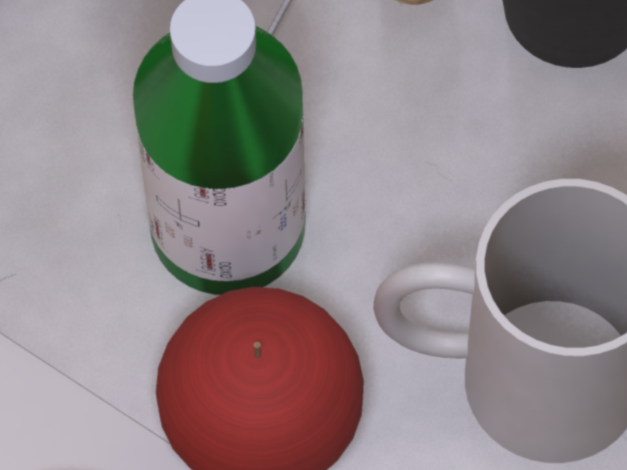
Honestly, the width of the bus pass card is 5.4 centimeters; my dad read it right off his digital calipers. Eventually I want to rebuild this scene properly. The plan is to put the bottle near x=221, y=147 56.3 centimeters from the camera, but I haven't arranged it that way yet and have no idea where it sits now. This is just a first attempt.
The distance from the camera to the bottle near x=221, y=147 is 112.9 centimeters.
